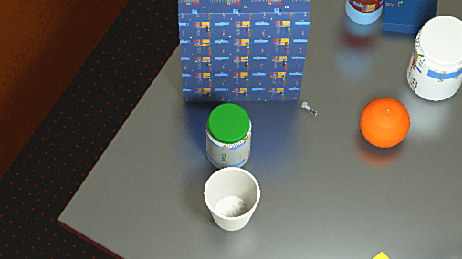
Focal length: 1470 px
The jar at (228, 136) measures 7 centimetres across.
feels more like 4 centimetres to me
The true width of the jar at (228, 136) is 7 centimetres.
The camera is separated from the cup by 229 centimetres.
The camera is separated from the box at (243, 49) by 217 centimetres.
